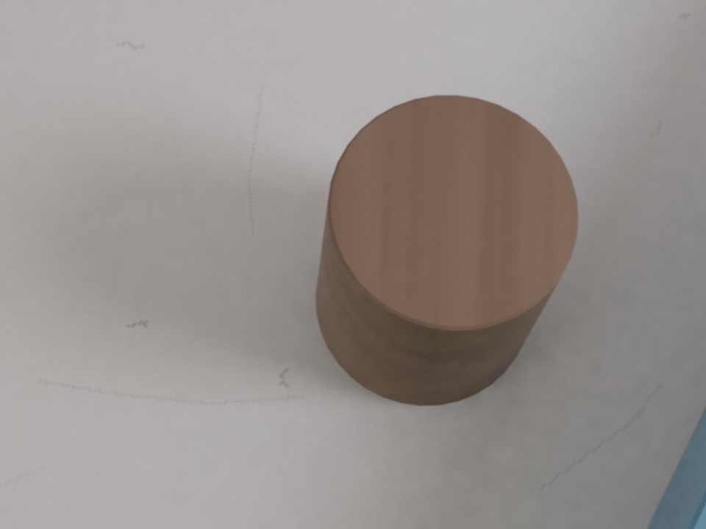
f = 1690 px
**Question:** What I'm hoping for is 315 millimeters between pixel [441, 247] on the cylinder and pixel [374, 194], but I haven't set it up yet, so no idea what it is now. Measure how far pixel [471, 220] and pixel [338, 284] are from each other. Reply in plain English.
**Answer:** I'd say 26 millimeters.

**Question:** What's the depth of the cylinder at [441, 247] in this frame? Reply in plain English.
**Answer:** Around 281 millimeters.

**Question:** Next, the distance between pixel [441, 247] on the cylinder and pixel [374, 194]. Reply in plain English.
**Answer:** roughly 14 millimeters

